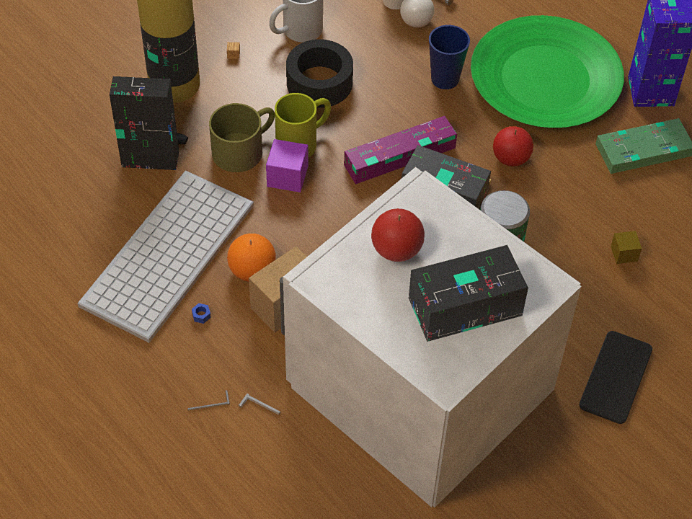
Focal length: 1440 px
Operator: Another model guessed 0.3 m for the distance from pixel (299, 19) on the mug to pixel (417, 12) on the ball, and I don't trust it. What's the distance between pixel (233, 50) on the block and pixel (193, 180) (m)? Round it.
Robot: 0.3
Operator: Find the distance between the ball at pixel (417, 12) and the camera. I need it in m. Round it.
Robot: 2.5
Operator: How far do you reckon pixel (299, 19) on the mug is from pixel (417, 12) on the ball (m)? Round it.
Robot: 0.2
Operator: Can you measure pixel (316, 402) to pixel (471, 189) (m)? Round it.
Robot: 0.4
